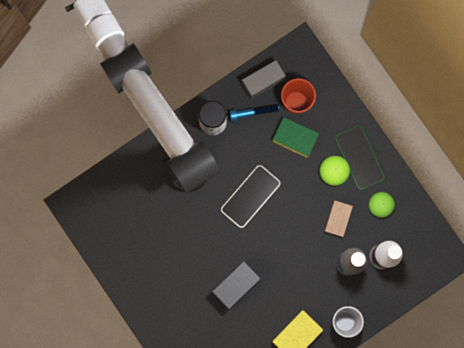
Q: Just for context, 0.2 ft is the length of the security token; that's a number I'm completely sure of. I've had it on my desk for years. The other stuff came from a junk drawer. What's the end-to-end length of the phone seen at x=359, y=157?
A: roughly 0.5 ft
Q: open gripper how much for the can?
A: roughly 0.2 ft
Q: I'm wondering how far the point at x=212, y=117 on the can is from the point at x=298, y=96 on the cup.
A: roughly 0.8 ft
